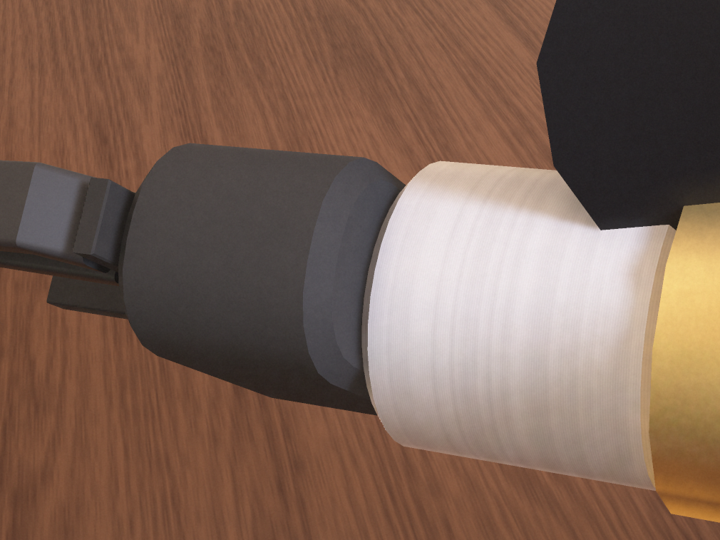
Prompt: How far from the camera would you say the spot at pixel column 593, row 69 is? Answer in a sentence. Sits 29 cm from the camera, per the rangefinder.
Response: The depth of the spot at pixel column 593, row 69 is 29 cm.

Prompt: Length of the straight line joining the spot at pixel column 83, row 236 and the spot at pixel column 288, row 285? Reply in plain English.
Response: Straight-line distance, the spot at pixel column 83, row 236 to the spot at pixel column 288, row 285: 5.2 cm.

